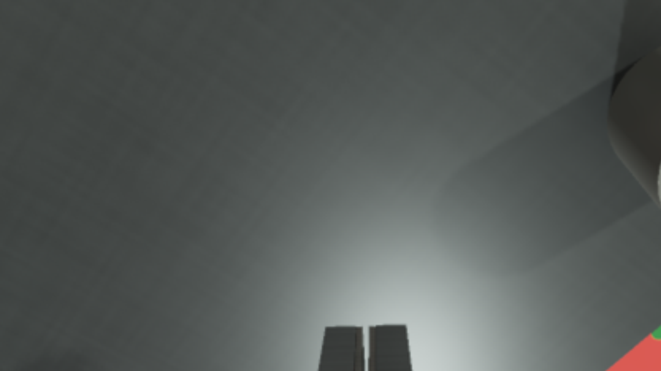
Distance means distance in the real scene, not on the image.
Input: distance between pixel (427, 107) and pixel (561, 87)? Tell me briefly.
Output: The straight-line distance between pixel (427, 107) and pixel (561, 87) is 37 mm.
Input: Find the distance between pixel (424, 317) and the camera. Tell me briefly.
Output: Pixel (424, 317) is at a depth of 209 mm.
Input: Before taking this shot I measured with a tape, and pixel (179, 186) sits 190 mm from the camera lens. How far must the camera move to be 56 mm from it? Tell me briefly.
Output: Going by the figure you gave, it's 134 mm.
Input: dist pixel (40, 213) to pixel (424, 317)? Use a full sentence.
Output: The vector from pixel (40, 213) to pixel (424, 317) has a length of 120 mm.
